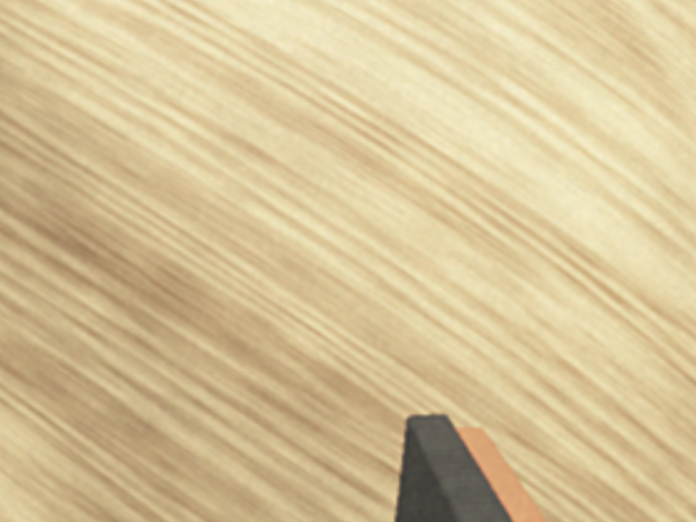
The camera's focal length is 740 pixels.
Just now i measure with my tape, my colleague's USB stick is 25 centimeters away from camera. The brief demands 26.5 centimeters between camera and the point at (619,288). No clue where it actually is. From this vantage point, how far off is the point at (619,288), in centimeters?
approximately 24.3 centimeters
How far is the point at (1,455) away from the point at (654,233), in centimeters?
approximately 24.6 centimeters
